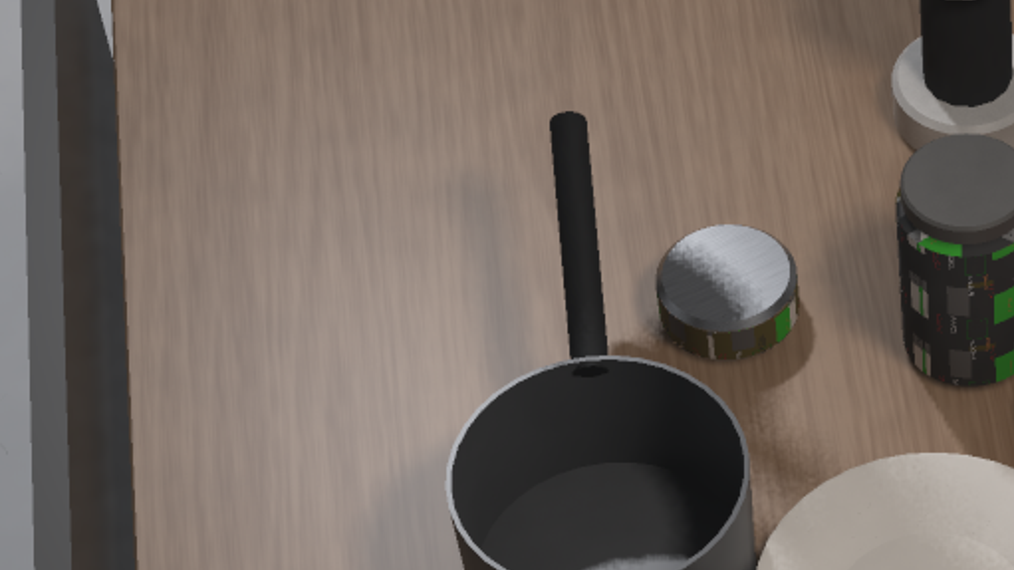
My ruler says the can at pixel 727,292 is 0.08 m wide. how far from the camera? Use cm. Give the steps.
Real size: about 8.0 cm (as stated)
Edge pixels: (657, 298), (797, 286)
Size in the image = sqrt((797 - 657)^2 + (298 - 286)^2) = 141 px
Focal length: about 4110 px
Depth = focal length * real size / size in the image = 4110 * 8.0 / 141 = 233.2 cm
